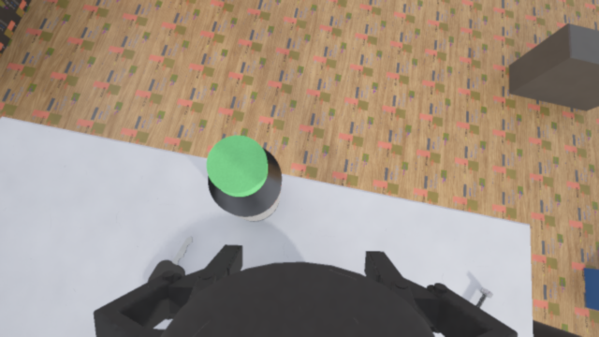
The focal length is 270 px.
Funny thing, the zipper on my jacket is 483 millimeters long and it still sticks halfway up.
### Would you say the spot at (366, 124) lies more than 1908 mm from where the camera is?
no

